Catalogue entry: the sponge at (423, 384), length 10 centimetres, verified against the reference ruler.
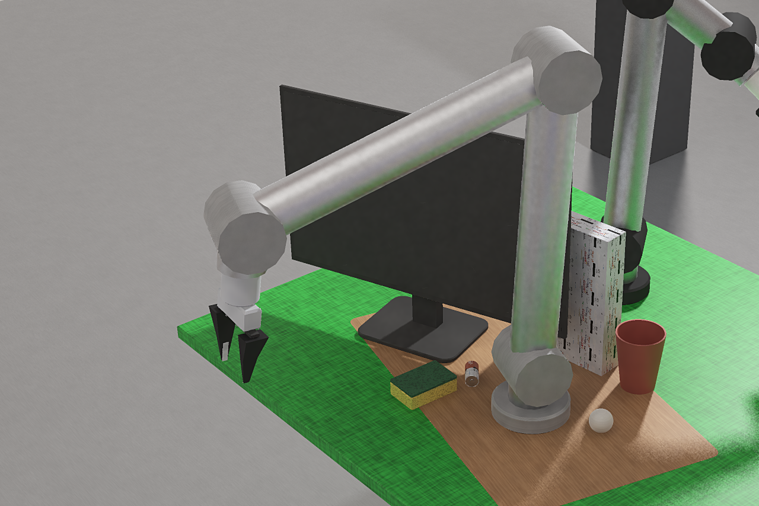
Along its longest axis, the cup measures 12 centimetres.
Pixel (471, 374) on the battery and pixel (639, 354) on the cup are 27 centimetres apart.
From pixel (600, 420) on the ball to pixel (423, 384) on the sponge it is 29 centimetres.
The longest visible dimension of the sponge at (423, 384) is 10 centimetres.
